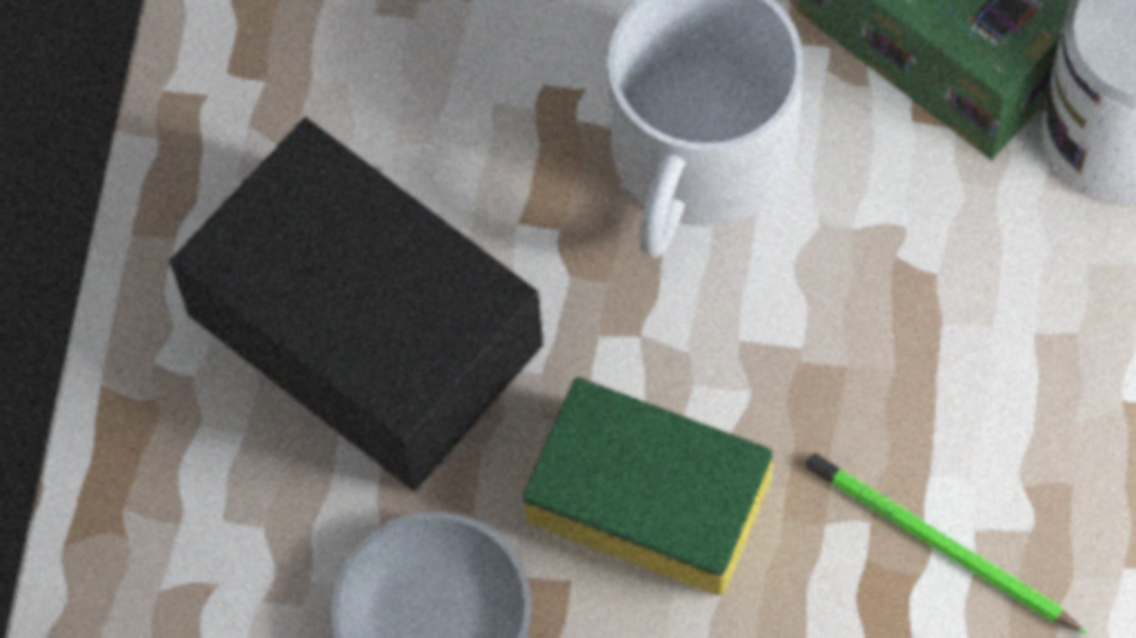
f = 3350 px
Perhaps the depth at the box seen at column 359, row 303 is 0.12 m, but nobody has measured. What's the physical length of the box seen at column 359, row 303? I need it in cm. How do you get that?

Depth ≈ 148.9 cm
Edge pixels: (228, 198), (491, 403)
Size in the image = √((491 − 228)² + (403 − 198)²) = 333 px
Actual size = depth × size in the image ÷ focal length = 148.9 × 333 ÷ 3350 = 14.8 cm
